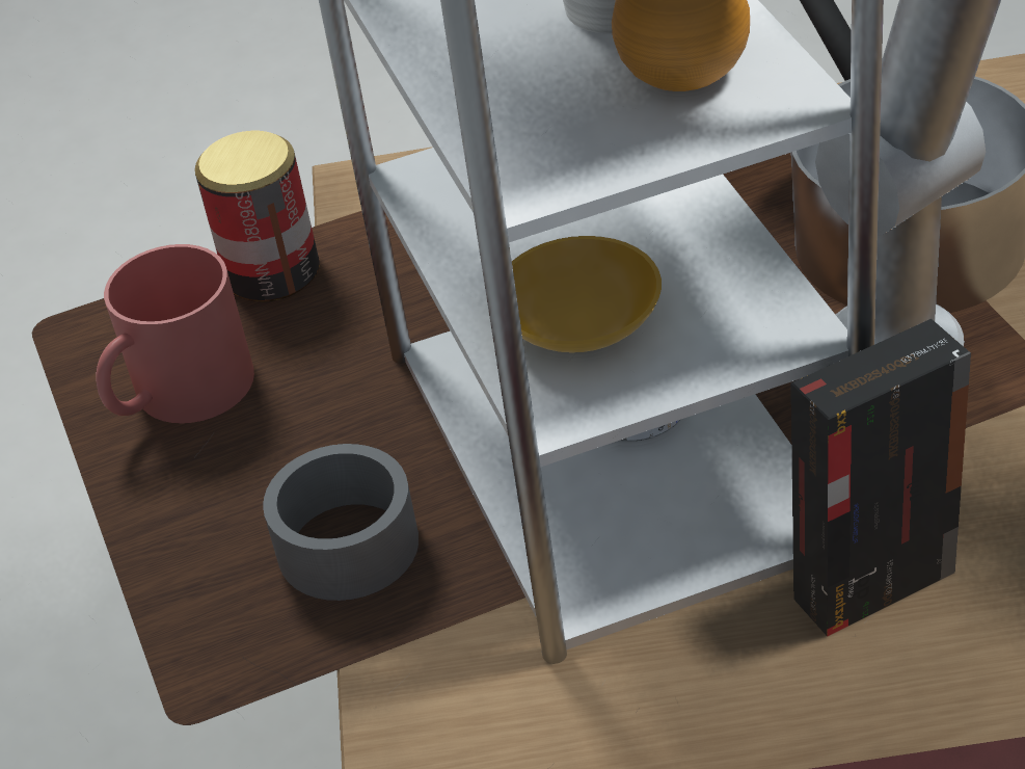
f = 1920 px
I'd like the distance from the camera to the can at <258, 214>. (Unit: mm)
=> 1391 mm
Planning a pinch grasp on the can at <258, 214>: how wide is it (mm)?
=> 72 mm
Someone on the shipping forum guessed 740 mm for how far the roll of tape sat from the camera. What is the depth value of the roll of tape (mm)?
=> 1272 mm
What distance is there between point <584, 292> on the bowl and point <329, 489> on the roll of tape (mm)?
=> 238 mm
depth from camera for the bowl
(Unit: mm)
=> 1144 mm
